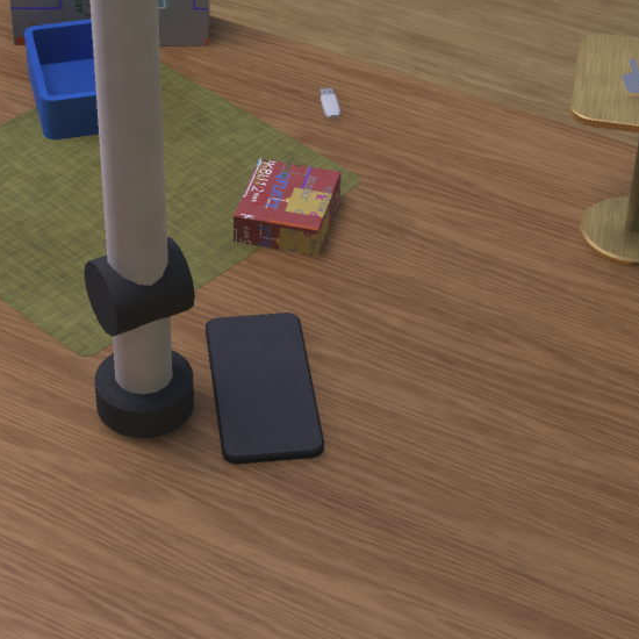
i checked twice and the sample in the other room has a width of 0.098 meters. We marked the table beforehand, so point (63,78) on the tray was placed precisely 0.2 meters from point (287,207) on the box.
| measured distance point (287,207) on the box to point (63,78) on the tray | 0.2 meters. |
